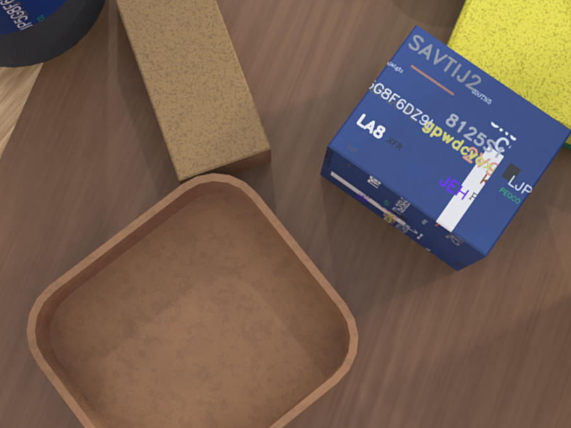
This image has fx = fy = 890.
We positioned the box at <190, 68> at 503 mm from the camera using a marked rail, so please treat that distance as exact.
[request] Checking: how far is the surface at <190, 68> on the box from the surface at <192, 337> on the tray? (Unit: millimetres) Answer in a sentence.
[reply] A string stretched from the surface at <190, 68> on the box to the surface at <192, 337> on the tray would measure 153 mm.
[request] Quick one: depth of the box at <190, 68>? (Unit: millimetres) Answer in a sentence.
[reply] The box at <190, 68> sits 503 mm from the camera.
